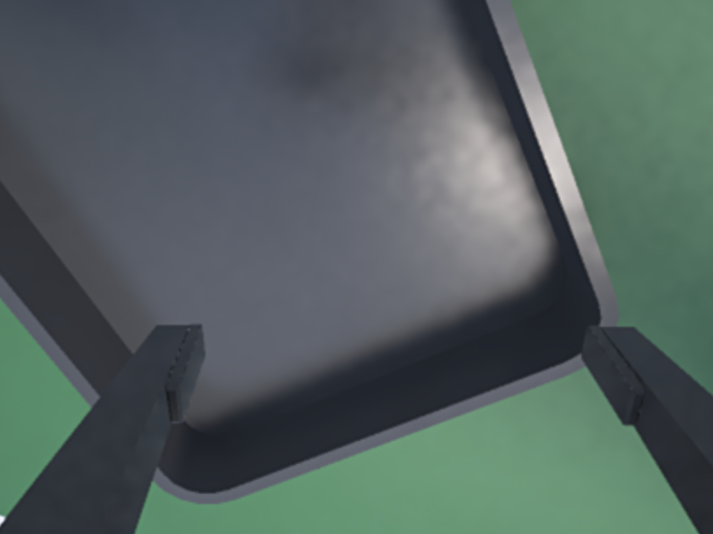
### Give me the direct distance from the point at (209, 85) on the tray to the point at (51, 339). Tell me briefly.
About 0.098 m, straight-line.

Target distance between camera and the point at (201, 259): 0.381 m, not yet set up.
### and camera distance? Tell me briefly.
It's about 0.209 m away.

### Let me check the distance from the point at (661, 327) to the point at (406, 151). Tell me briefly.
Around 0.125 m.

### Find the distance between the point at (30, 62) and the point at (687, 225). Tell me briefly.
Around 0.23 m, point to point.

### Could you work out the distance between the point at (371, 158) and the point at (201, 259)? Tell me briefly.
Around 0.072 m, point to point.

